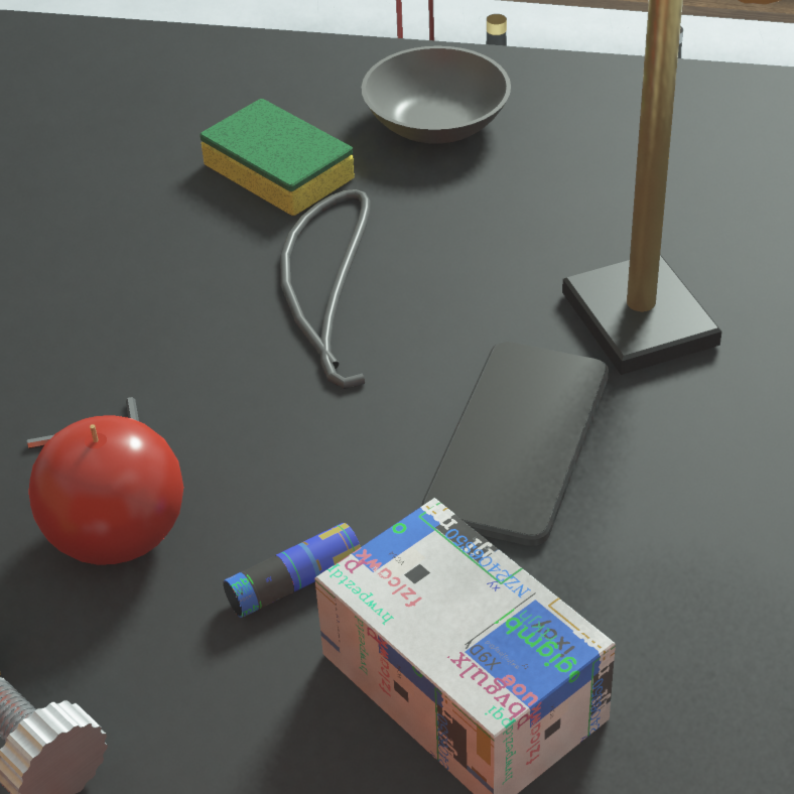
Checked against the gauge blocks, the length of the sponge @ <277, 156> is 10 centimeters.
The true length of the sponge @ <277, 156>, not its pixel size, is 10 centimeters.
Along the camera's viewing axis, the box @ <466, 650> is 83 centimeters out.
